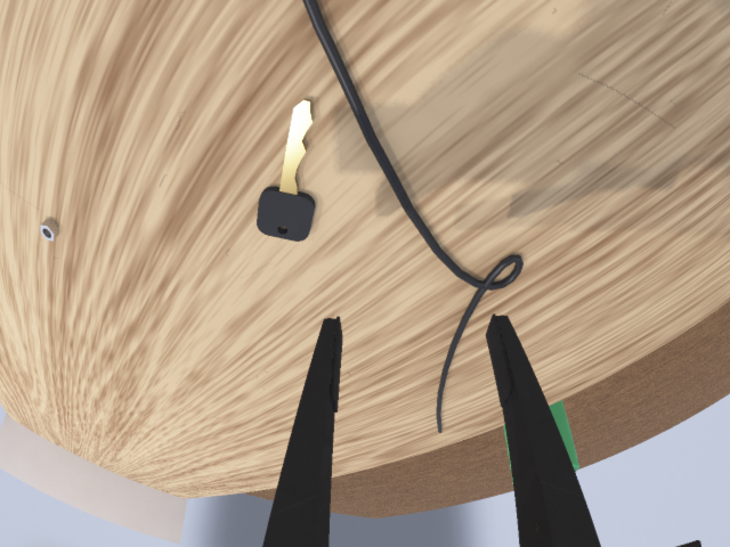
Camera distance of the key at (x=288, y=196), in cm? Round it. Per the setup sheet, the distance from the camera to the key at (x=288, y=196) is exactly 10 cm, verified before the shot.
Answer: 10 cm
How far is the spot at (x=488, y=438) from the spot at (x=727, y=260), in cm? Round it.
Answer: 199 cm
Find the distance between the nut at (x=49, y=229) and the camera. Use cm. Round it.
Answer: 11 cm
